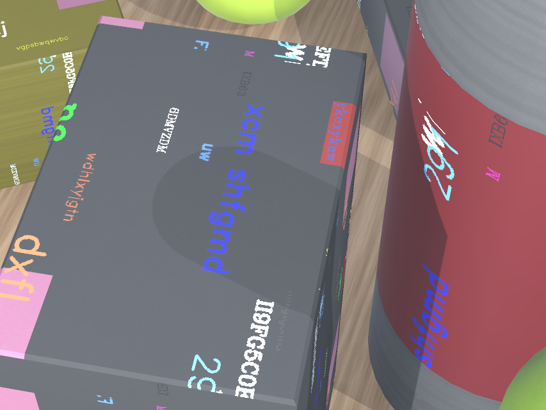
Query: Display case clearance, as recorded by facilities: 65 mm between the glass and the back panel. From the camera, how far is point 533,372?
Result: Approximately 234 mm.
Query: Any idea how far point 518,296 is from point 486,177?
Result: Approximately 42 mm.
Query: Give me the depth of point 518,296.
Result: Approximately 310 mm.
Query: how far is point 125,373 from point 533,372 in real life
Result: Approximately 78 mm.
